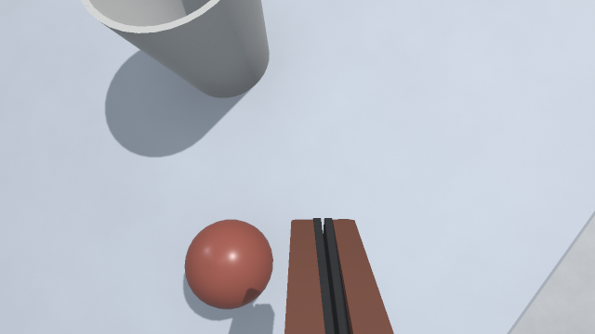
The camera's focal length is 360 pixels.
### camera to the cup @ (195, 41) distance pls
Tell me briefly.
Close to 15.4 cm.

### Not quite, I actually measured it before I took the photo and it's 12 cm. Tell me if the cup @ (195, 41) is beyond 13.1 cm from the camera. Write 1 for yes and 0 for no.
0

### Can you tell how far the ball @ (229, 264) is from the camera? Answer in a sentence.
That's 12.3 cm.

